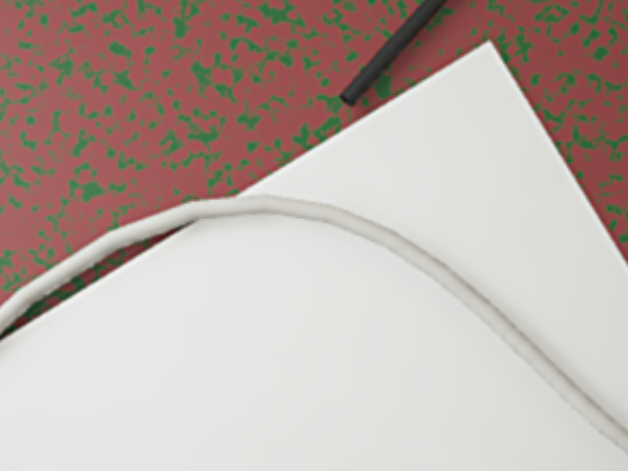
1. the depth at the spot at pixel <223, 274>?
23.2 centimetres
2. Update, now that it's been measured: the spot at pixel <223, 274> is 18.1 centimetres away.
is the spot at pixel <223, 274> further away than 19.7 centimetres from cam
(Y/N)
N
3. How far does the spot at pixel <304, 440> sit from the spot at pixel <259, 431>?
1.1 centimetres
